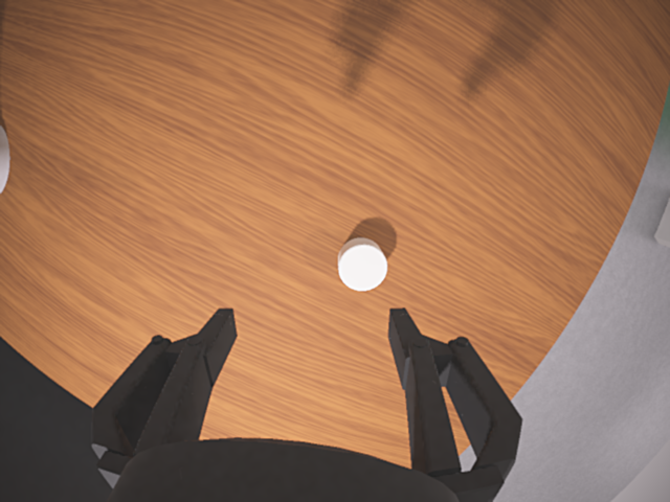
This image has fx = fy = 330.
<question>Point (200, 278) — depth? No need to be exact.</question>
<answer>approx. 27 centimeters</answer>
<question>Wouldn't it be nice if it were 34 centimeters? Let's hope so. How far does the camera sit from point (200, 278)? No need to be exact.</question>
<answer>approx. 27 centimeters</answer>
